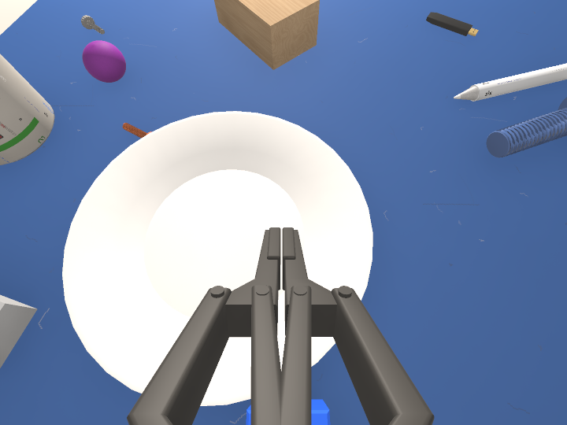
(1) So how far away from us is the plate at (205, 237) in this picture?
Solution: The plate at (205, 237) sits about 20.9 cm away.
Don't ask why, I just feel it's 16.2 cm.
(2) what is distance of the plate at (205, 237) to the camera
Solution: Its depth is about 20.9 cm.
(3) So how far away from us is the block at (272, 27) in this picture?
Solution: I'd say 24.4 cm.
